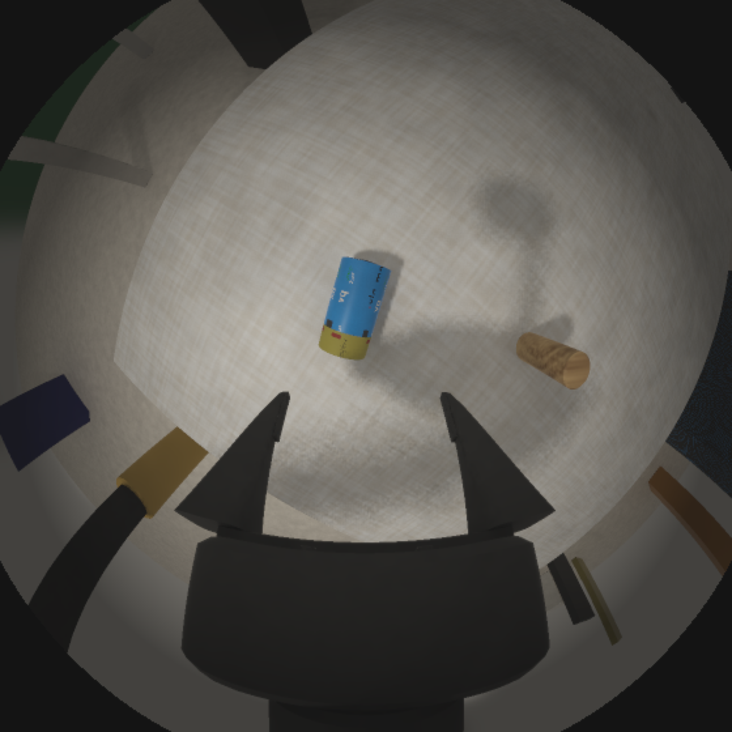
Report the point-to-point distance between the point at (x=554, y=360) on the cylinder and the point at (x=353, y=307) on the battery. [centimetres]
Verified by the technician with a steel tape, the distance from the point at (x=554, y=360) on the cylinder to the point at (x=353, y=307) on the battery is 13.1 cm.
13.1cm
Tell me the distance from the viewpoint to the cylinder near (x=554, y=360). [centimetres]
13.2cm
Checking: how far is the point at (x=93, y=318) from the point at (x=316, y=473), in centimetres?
201.9cm
